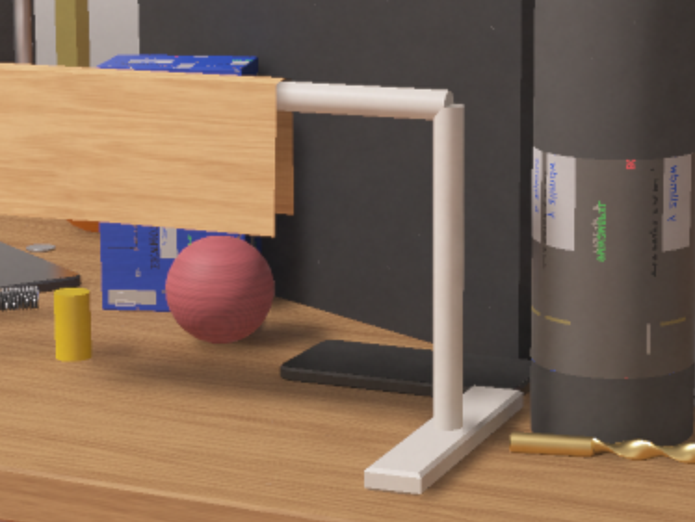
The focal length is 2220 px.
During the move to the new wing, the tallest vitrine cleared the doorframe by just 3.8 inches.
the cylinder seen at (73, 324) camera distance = 52.6 inches
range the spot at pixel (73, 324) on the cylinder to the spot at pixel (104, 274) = 5 inches
